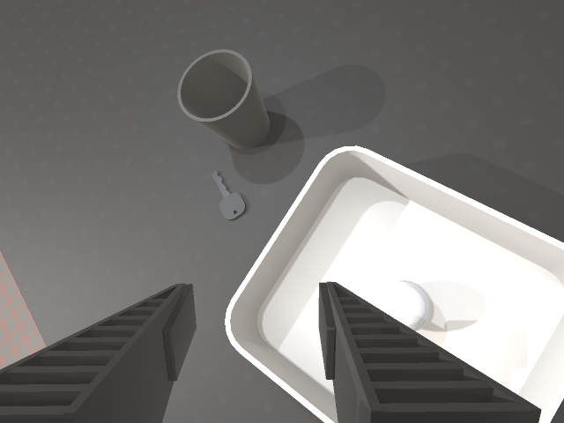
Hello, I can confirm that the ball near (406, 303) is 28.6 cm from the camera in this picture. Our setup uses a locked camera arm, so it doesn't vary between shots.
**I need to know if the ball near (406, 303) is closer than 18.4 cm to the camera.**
No

